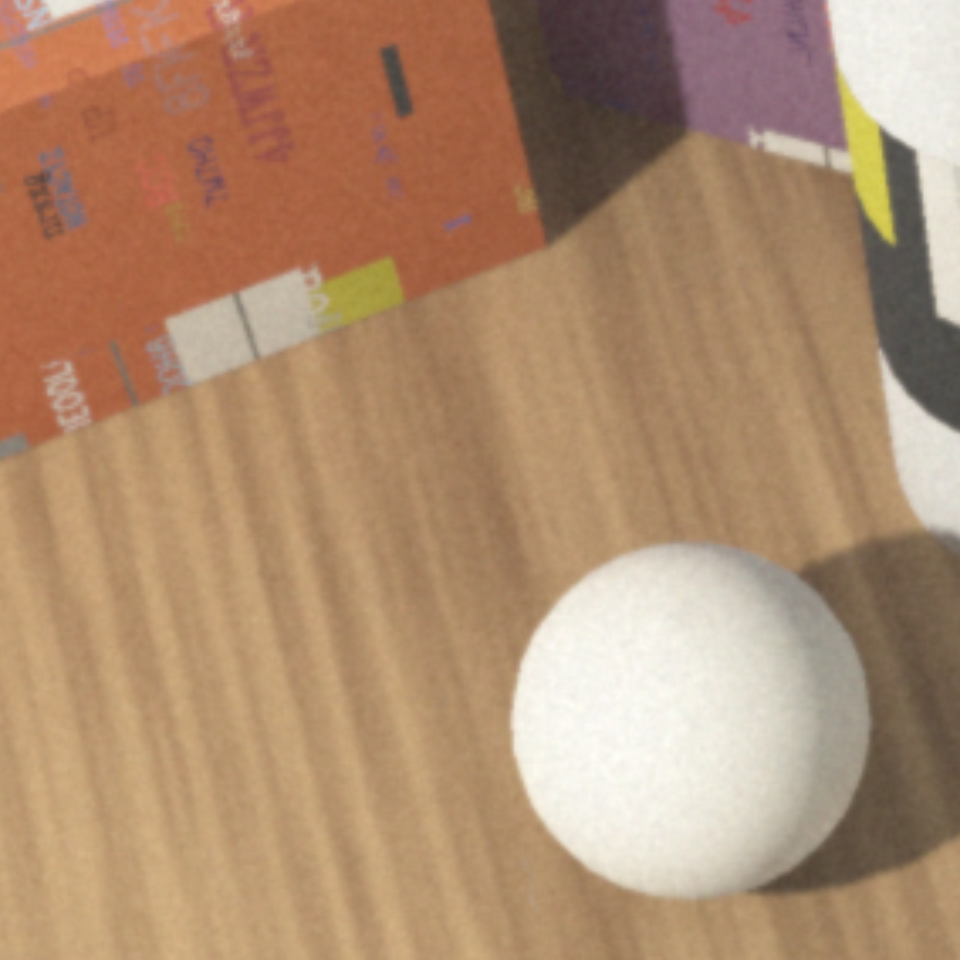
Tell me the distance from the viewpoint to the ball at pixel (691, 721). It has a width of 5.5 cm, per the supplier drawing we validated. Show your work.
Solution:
Real size = 5.5 cm, as given
Edges: (515, 720), (867, 720)
Size in pixels = 867 - 515 = 352 px
Focal length ≈ 4850 px
Depth = focal length × real size / size in pixels = 4850 × 5.5 / 352 = 75.8 cm
